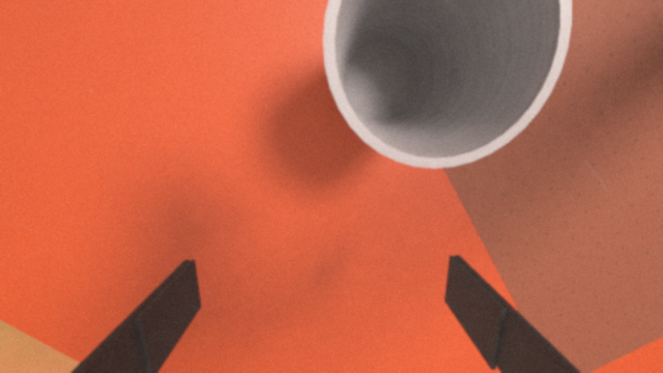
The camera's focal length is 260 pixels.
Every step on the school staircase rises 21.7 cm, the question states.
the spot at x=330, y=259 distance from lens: 17.9 cm
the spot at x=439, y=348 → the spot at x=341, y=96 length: 21.8 cm
